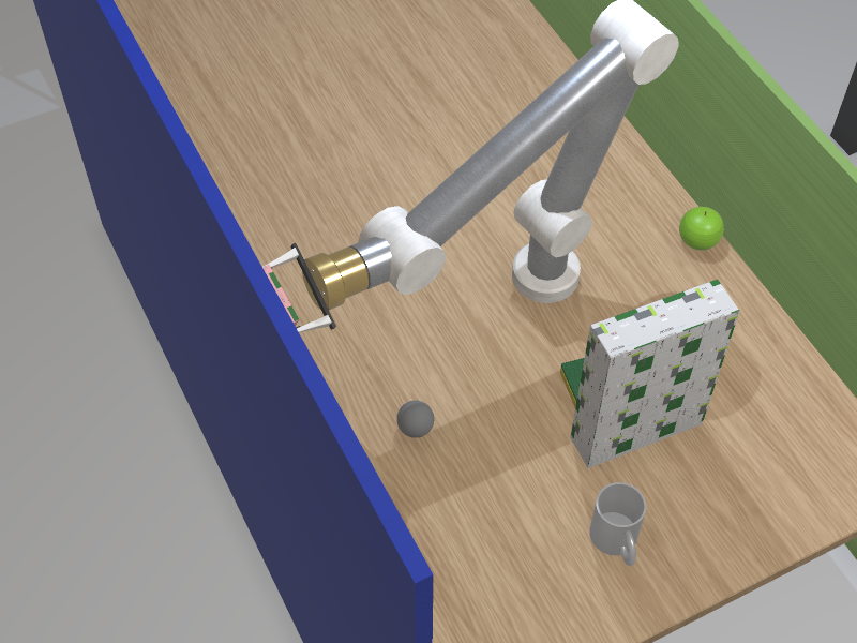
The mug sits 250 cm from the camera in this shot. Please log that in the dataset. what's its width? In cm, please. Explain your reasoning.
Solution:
Depth = 250.0 cm (your figure)
Edge pixels: (593, 517), (640, 527)
Size in the image = sqrt((640 - 593)^2 + (527 - 517)^2) = 48 px
Focal length ≈ 1330 px
Actual size = depth * size in the image / focal length = 250.0 * 48 / 1330 = 9.0 cm
